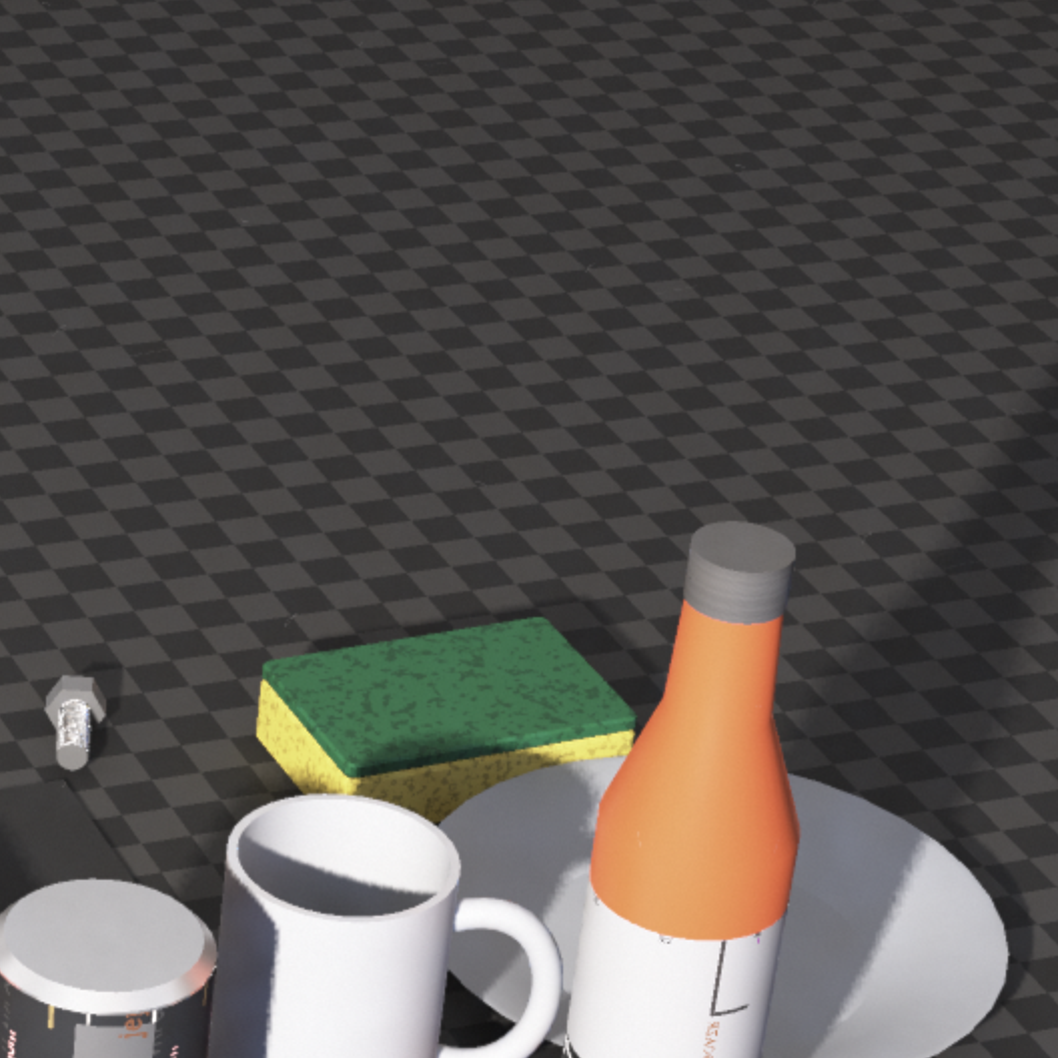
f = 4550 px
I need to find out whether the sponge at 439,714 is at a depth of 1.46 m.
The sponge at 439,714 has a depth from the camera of 1.6 m.
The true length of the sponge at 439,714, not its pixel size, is 0.13 m.
